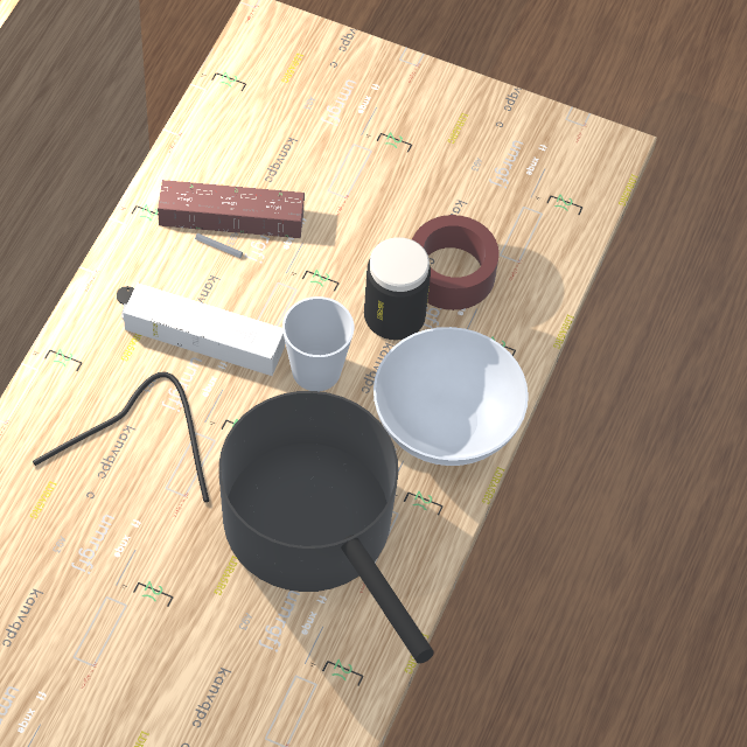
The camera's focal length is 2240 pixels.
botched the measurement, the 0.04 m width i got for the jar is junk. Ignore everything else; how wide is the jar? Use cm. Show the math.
Depth: about 263.1 cm
Endpoints: (365, 286), (427, 290)
Size in the image = sqrt((427 - 365)^2 + (290 - 286)^2) = 62 px
Physical size = depth * size in the image / focal length = 263.1 * 62 / 2240 = 7.3 cm
